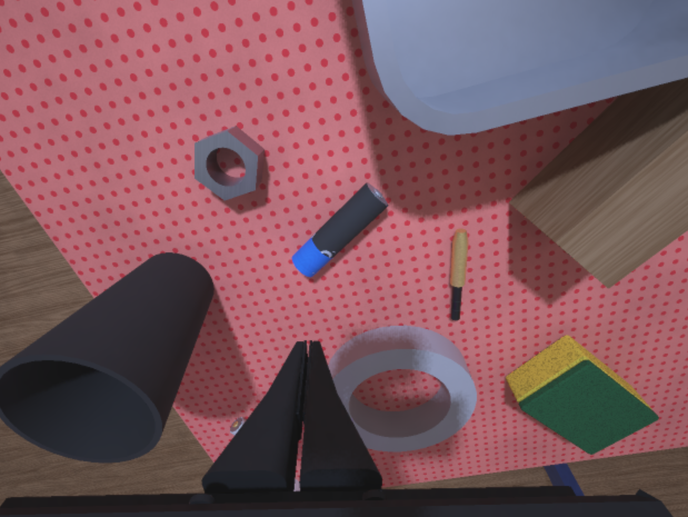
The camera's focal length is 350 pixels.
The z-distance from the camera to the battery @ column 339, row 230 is 20 cm.
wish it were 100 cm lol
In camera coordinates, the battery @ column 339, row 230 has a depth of 20 cm.
